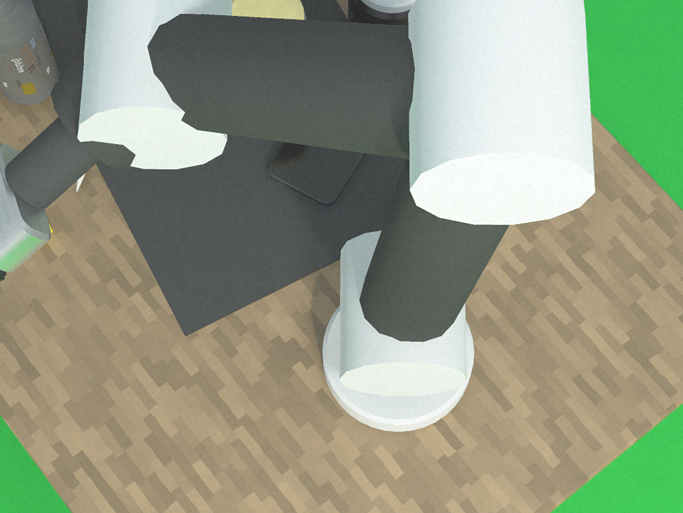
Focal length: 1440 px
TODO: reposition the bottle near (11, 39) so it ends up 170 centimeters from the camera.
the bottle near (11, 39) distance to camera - 136.4 centimeters
